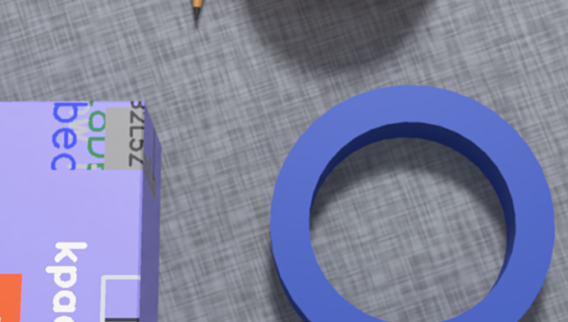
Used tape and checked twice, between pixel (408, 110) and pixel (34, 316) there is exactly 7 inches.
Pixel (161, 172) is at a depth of 24.8 inches.
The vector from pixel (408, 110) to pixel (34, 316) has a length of 7 inches.
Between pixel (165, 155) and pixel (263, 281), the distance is 2.7 inches.
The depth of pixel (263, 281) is 24.3 inches.
